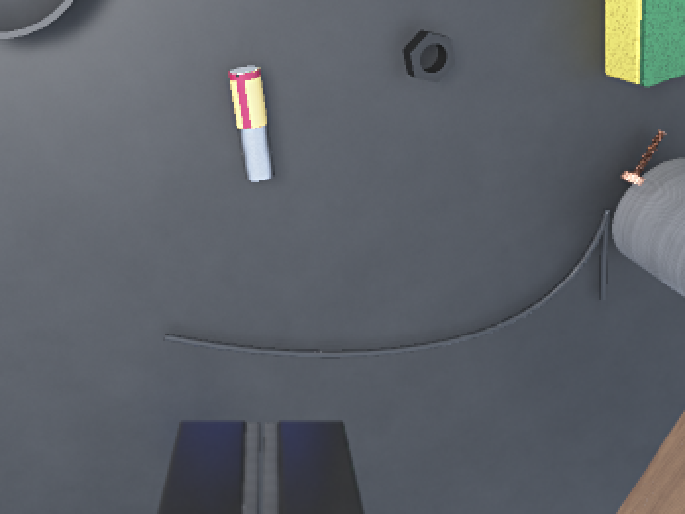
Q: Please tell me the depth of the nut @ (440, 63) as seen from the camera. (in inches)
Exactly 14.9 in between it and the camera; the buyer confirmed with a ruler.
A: 14.9 in.
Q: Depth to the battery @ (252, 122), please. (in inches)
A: About 14 in.
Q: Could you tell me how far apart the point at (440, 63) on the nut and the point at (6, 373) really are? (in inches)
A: About 14.1 in.
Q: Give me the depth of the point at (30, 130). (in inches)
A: About 13.5 in.
